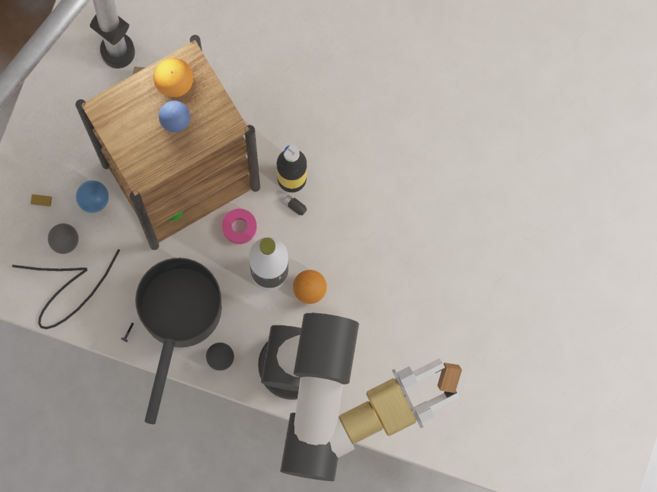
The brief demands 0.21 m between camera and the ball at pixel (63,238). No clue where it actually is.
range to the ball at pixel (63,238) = 3.92 m
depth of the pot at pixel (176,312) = 3.96 m
